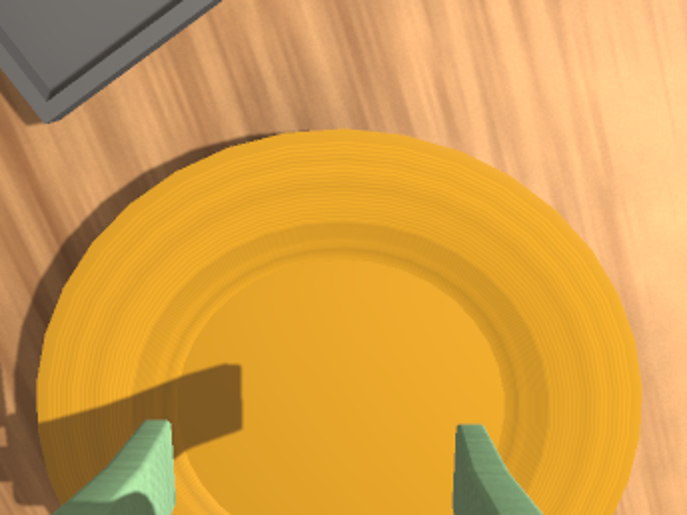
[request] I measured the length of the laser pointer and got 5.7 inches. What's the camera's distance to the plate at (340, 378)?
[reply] around 9.4 inches
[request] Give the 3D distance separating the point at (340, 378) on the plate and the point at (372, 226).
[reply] around 2.1 inches
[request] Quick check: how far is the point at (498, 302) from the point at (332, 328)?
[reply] around 2.1 inches
